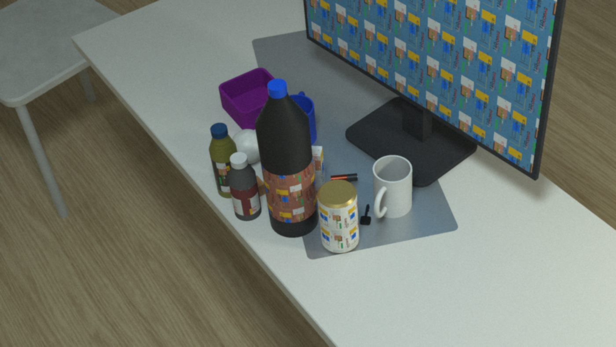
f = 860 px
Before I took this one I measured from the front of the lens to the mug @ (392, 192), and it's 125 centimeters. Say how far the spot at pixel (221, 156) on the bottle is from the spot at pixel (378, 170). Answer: Approx. 23 centimeters
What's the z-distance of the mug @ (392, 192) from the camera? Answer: 125 centimeters
